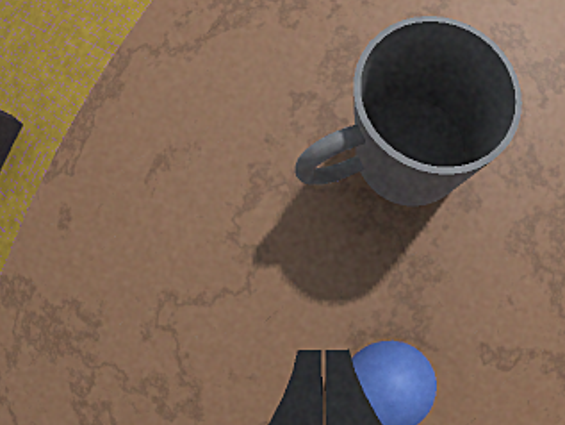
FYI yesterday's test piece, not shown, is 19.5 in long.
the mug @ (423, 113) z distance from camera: 10.5 in
